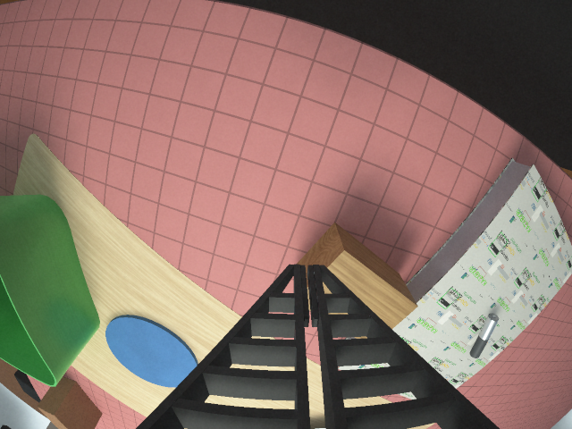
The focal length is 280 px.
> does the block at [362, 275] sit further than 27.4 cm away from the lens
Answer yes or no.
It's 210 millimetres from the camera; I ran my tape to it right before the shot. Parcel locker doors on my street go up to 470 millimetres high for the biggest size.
no
